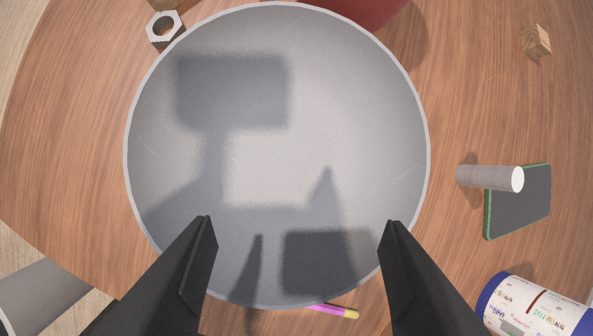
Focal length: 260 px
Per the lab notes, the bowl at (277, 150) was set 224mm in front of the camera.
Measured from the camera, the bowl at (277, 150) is 224mm away.
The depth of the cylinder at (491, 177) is 201mm.
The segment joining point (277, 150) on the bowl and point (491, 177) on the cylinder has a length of 207mm.
